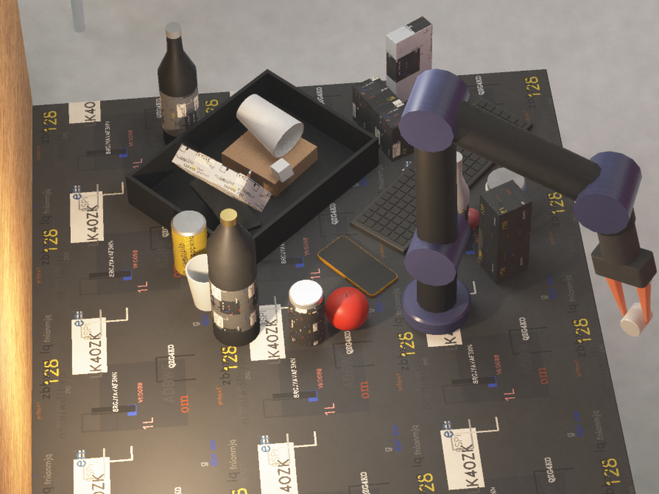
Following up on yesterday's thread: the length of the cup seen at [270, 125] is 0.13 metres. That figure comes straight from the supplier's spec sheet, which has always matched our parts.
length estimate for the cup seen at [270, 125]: 0.13 metres
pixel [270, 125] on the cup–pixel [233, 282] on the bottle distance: 0.45 metres
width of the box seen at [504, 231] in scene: 0.09 metres
